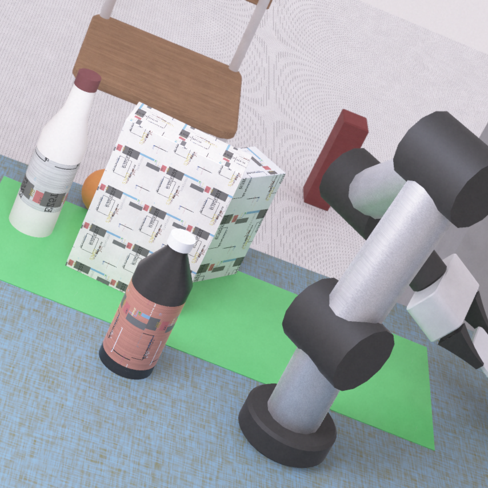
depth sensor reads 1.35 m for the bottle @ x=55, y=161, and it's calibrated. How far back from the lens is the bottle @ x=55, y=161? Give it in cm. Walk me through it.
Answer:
Depth = 135.0 cm (from the question)
No estimate is needed, so the answer is 135.0 cm.
